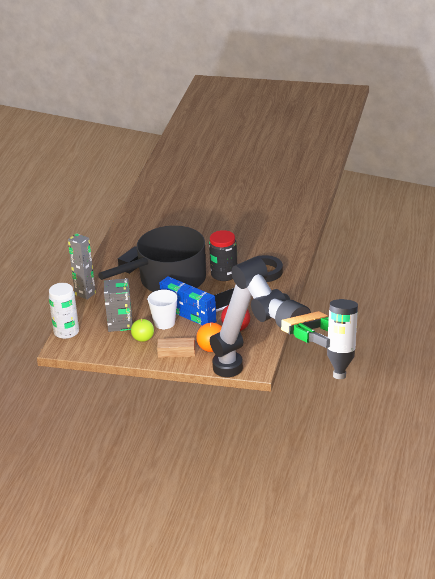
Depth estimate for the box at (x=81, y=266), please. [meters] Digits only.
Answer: 3.98
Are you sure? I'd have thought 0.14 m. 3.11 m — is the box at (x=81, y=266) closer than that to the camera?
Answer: No.
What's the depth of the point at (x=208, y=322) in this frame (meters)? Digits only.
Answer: 3.89
